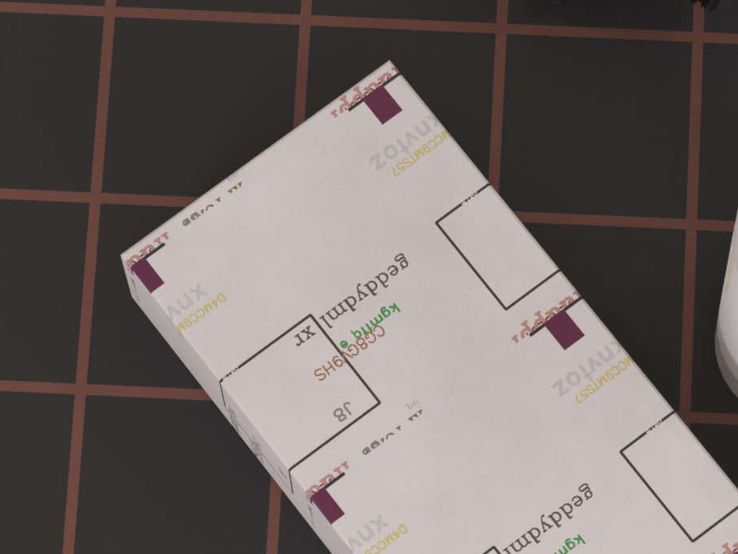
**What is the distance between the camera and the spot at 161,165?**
~1.208 m

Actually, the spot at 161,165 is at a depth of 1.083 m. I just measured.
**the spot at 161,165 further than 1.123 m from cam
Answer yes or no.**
No

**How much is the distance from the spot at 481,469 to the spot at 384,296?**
~0.049 m

